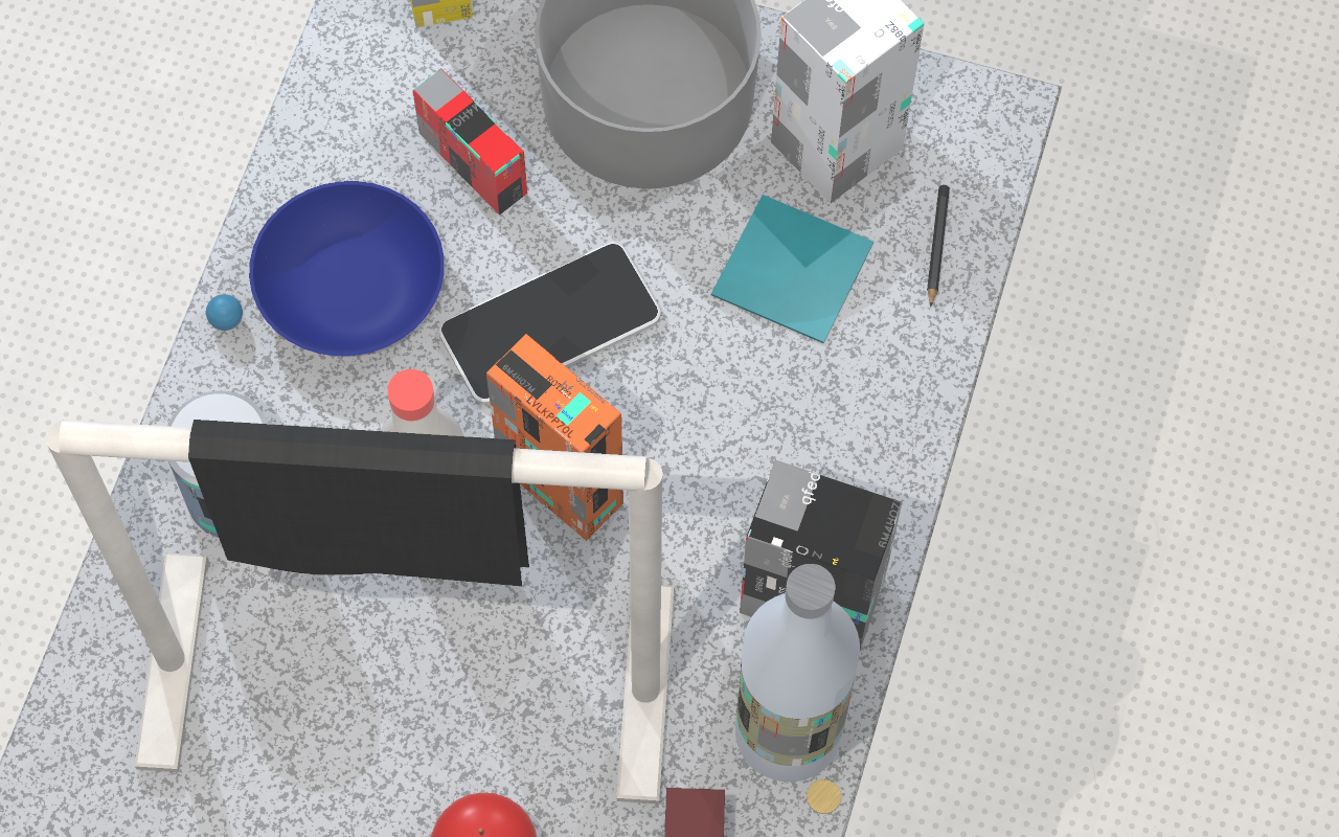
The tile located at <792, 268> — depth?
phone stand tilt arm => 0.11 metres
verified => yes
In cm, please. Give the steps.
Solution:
Physical span ≈ 9.4 cm
Endpoints: (736, 244), (849, 292)
Apparent span = √((849 - 736)² + (292 - 244)²) = 123 px
Focal length ≈ 2860 px
Distance = focal length × physical span / apparent span = 2860 × 9.4 / 123 = 218.6 cm
